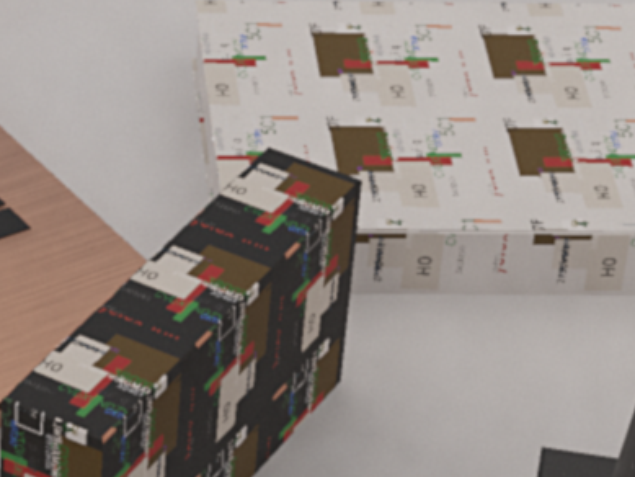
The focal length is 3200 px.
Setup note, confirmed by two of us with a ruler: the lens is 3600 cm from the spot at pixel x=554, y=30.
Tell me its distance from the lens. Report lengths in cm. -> 3600 cm can't be right. It looks like about 136 cm.
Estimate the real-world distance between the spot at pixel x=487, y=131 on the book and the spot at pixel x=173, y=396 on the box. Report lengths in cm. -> 28.1 cm
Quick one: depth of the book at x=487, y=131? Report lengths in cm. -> 129.2 cm
